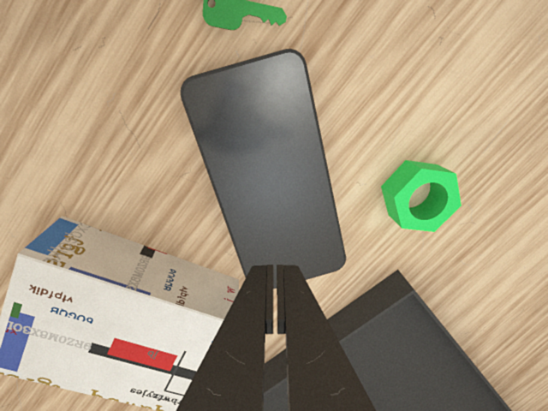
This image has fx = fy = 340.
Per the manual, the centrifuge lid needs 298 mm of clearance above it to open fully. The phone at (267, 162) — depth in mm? 195 mm
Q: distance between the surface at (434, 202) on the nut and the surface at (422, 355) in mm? 140 mm
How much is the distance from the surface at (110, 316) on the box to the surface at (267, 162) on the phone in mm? 120 mm
